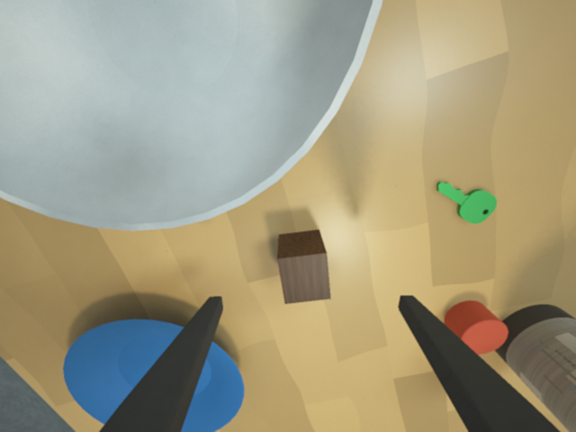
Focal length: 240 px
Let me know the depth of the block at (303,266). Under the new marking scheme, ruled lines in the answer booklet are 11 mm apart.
147 mm or so.
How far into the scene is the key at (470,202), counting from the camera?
I'd estimate 166 mm.
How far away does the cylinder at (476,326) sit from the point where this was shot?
Around 181 mm.
